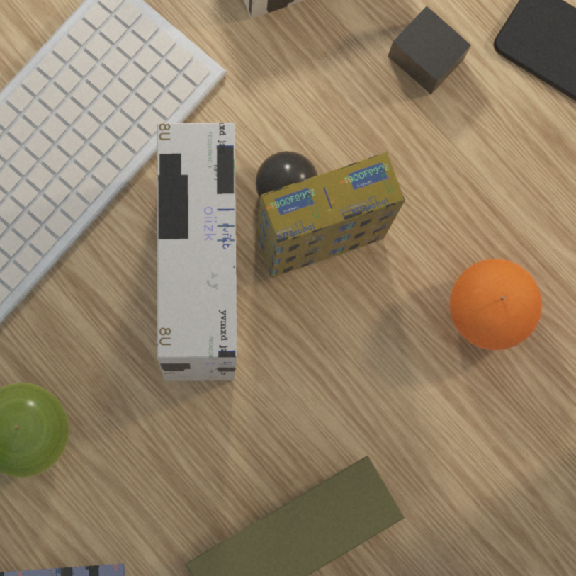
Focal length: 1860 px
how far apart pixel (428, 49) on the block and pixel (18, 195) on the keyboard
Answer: 0.36 metres
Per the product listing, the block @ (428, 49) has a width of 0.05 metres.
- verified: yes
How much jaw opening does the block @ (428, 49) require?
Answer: 0.05 metres
